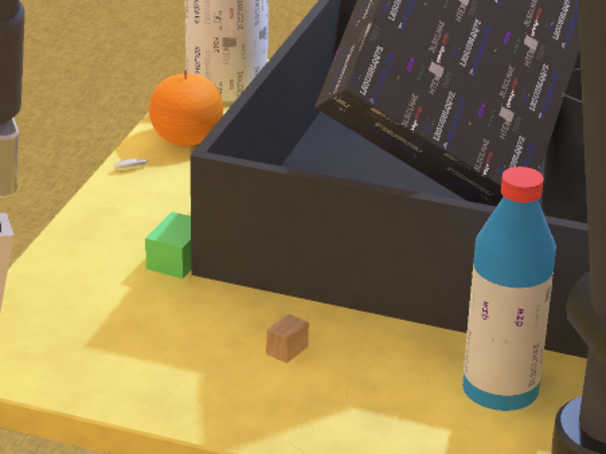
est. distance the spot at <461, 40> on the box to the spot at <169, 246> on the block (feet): 1
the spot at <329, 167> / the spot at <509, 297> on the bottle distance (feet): 1.3
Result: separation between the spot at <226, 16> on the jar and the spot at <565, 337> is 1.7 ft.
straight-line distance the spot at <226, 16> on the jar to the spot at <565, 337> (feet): 1.7
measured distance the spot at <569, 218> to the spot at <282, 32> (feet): 8.1
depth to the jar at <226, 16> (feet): 5.4
